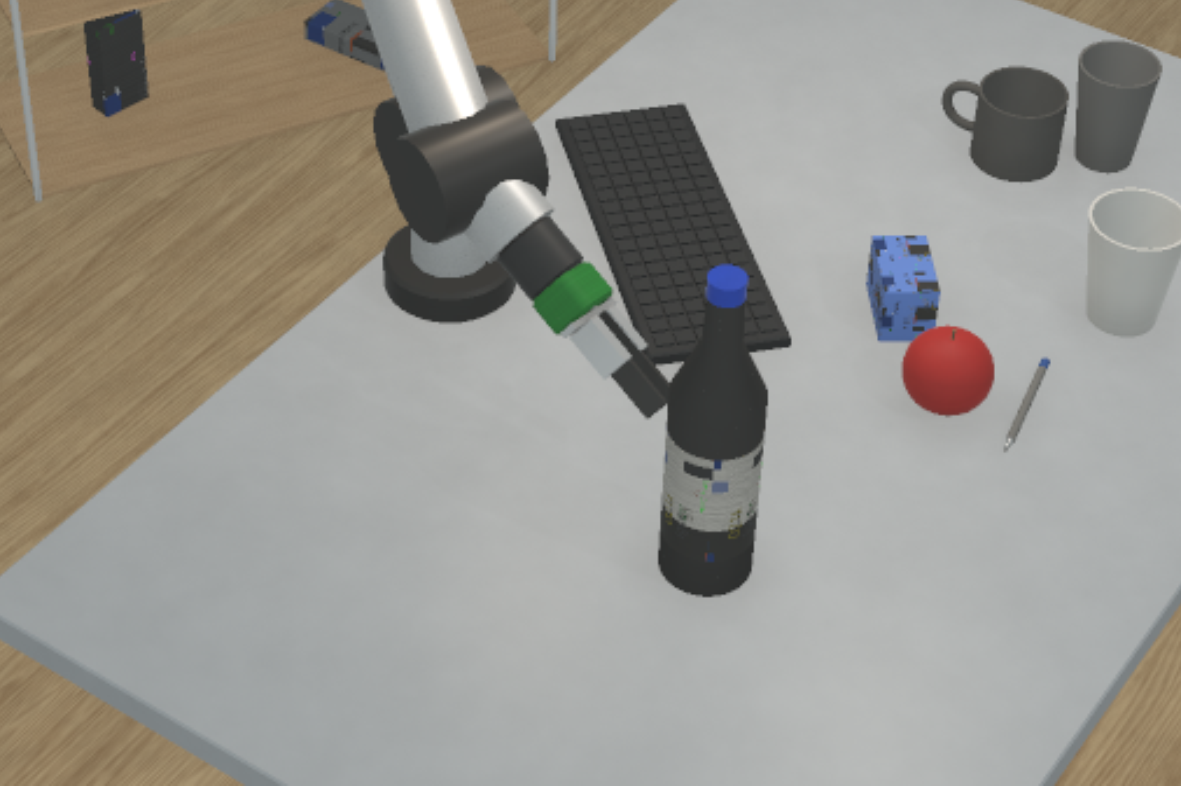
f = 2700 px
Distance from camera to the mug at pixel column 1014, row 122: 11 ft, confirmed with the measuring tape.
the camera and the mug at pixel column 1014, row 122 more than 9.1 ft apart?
Yes.
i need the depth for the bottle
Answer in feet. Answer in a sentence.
That's 8.9 ft.
